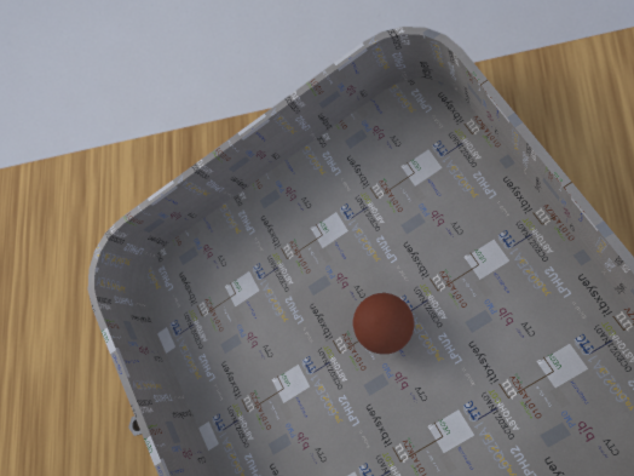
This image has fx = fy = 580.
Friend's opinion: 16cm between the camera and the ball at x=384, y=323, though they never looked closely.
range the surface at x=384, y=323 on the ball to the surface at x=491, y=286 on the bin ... 7.3cm.
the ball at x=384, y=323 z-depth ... 32.6cm.
